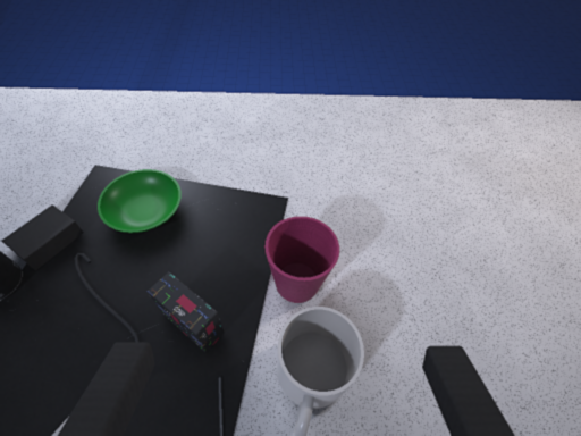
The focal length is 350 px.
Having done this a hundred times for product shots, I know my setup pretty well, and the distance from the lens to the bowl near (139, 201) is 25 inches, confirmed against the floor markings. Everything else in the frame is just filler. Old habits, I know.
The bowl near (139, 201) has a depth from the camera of 25 inches.
